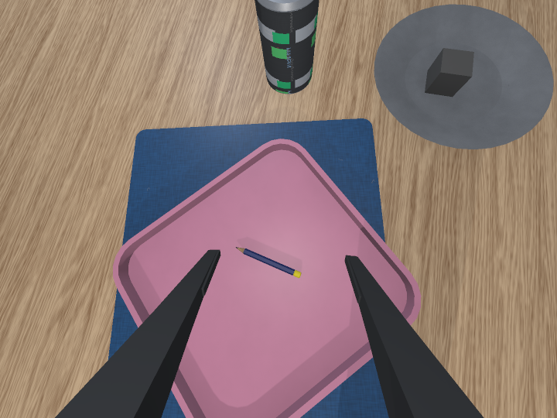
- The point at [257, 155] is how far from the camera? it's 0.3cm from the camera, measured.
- Roughly 30.1cm. The 0.3cm figure must have the wrong number or unit.
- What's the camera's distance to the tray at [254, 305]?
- 27.6cm.
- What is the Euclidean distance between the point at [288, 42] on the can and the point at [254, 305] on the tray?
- 29.6cm.
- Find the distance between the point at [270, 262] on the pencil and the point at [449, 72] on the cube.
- 31.5cm.
